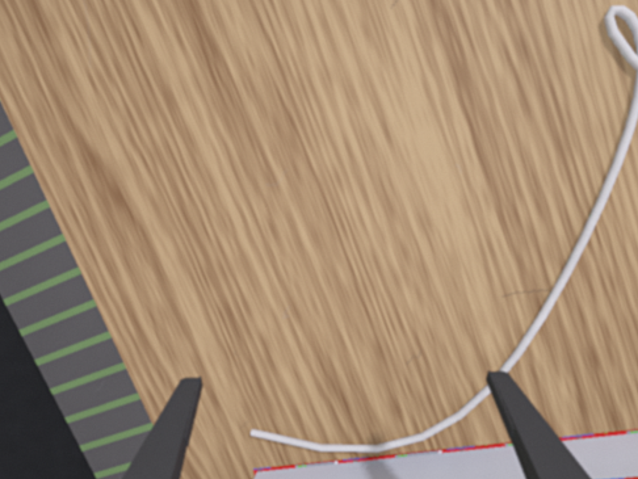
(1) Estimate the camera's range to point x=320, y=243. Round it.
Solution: 22 cm
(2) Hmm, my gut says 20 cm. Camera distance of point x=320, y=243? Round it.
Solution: 22 cm
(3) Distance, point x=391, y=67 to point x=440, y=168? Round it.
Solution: 5 cm
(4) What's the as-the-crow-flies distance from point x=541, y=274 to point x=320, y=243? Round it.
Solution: 10 cm
